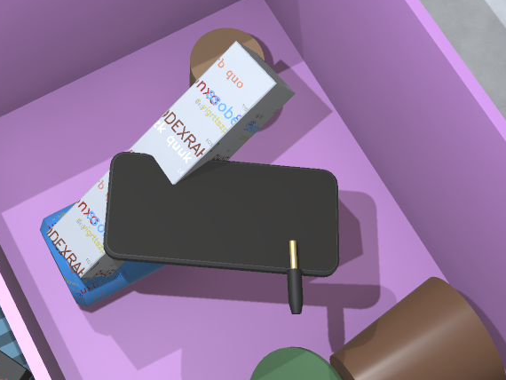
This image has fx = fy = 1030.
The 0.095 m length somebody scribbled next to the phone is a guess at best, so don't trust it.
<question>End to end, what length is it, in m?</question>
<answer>0.145</answer>
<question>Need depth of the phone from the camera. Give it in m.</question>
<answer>0.638</answer>
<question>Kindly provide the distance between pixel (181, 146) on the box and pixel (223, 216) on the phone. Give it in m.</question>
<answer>0.051</answer>
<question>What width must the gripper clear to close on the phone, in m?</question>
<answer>0.071</answer>
